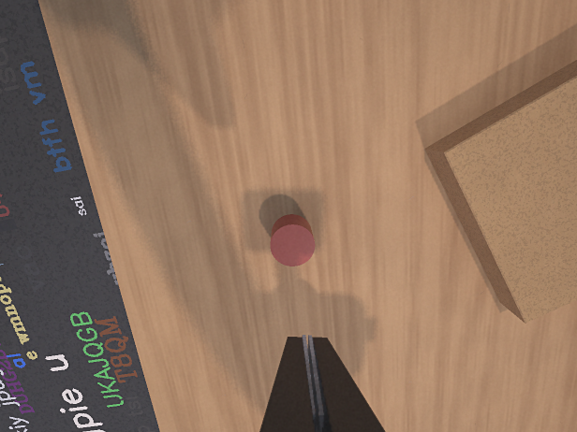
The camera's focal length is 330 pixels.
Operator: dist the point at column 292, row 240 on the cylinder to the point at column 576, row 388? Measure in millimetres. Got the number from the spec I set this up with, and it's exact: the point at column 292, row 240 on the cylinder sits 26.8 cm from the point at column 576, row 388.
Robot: 268mm
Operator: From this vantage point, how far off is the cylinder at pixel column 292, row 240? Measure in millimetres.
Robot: about 208mm
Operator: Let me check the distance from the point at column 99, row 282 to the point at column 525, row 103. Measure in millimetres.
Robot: about 301mm
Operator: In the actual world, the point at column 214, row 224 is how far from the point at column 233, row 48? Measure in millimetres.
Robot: about 114mm
